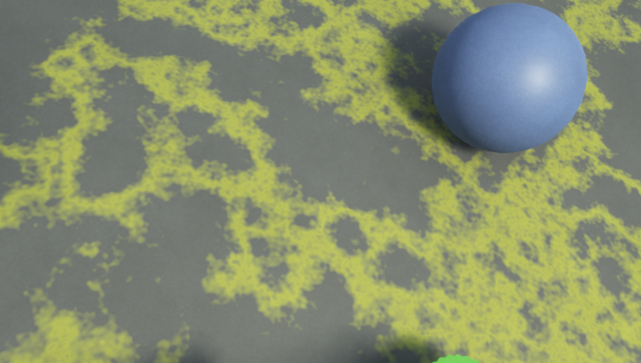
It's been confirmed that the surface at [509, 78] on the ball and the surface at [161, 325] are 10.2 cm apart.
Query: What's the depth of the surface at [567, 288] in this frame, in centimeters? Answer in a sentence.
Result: The range from the camera to the surface at [567, 288] is 15.8 cm.
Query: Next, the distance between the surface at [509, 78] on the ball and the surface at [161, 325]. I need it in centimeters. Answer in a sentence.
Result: Taking depth into account, the surface at [509, 78] on the ball and the surface at [161, 325] are 10.2 cm apart.
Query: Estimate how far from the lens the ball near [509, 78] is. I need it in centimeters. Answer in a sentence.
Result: The z-distance from the camera to the ball near [509, 78] is 14.4 cm.
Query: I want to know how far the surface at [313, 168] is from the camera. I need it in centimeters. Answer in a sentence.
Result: Relative to the camera, the surface at [313, 168] sits at a depth of 15.6 cm.
